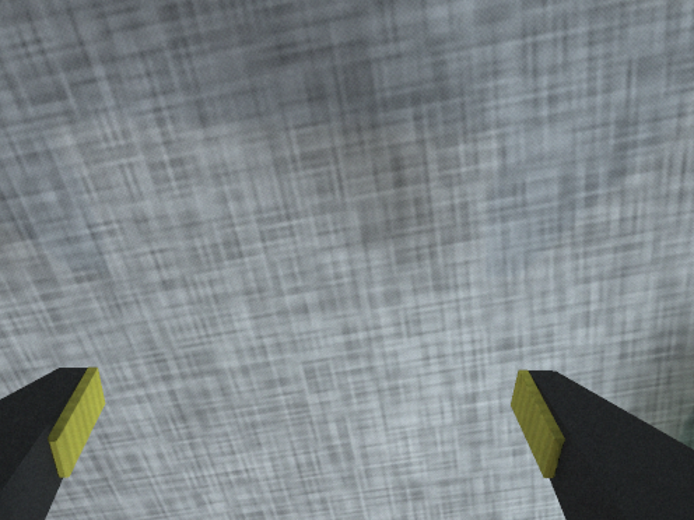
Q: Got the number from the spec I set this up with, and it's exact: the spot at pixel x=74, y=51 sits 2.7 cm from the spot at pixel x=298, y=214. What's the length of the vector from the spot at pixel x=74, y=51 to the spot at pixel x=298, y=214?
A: 2.7 cm
